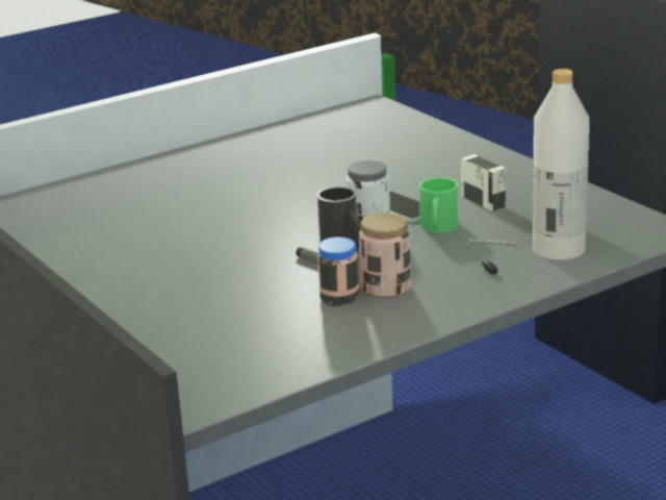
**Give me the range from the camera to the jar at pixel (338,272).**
7.4 feet

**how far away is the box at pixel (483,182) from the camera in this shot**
8.5 feet

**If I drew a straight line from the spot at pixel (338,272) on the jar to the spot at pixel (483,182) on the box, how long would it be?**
1.5 feet

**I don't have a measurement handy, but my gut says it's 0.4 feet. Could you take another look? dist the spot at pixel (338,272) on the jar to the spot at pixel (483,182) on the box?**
1.5 feet

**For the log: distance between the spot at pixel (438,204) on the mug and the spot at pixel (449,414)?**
3.8 feet

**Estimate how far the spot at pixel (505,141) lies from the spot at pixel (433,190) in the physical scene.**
8.8 feet

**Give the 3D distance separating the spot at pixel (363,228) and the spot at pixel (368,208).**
0.8 feet

